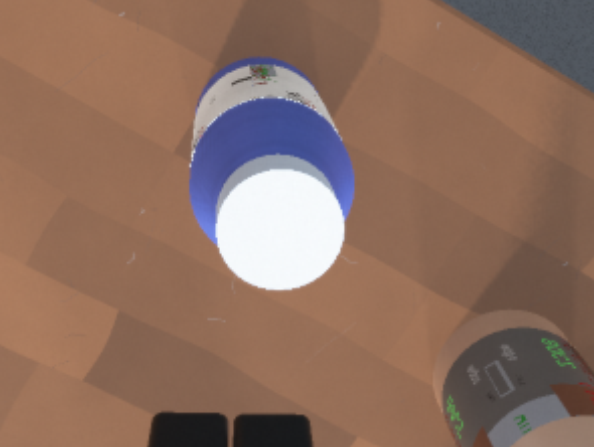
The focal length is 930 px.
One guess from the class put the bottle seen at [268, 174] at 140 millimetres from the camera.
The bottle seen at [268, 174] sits 214 millimetres from the camera.
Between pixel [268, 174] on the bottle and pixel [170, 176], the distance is 118 millimetres.
